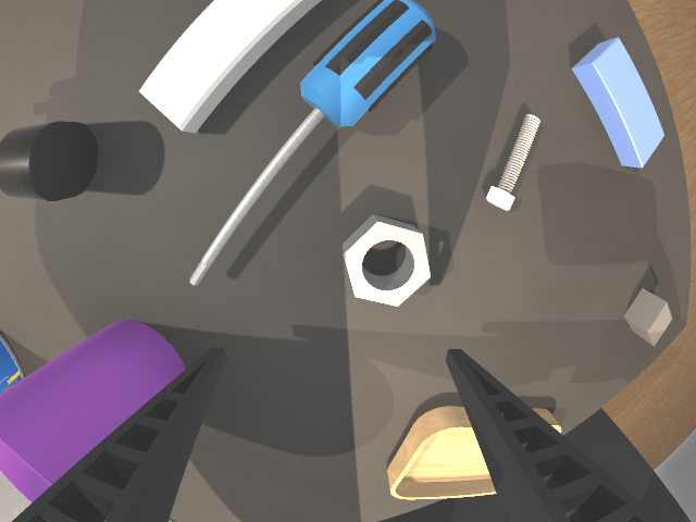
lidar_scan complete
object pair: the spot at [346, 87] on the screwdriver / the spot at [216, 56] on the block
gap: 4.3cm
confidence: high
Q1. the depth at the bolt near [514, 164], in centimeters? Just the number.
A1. 9.3

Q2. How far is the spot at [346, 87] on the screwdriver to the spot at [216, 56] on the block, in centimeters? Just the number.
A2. 4.3

